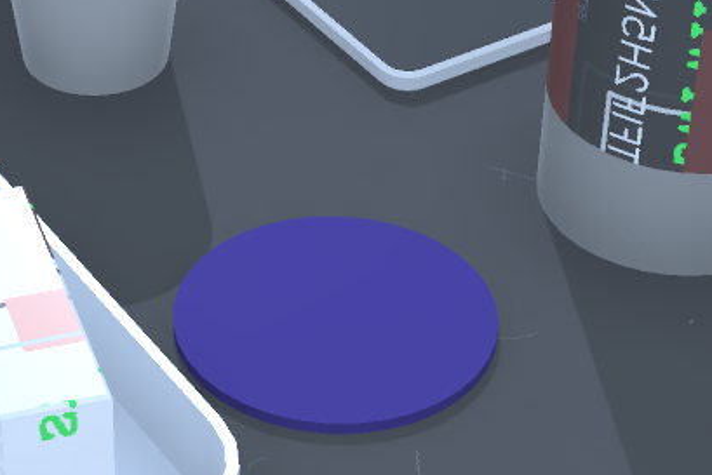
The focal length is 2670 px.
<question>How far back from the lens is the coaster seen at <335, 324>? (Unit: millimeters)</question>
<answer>819</answer>
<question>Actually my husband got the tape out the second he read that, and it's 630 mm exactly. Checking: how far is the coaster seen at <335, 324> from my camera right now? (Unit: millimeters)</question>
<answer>630</answer>
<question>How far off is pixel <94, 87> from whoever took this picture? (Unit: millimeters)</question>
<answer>704</answer>
